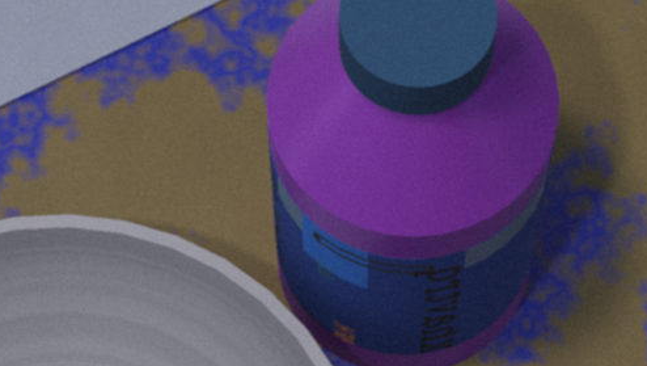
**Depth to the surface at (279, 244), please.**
58cm

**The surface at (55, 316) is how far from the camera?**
58.9cm

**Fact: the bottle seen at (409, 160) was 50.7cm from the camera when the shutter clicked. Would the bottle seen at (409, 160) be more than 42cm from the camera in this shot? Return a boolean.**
true

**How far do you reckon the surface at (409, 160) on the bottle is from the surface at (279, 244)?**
8.1cm

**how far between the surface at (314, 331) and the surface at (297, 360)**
3.2cm

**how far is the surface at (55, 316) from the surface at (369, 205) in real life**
10.6cm

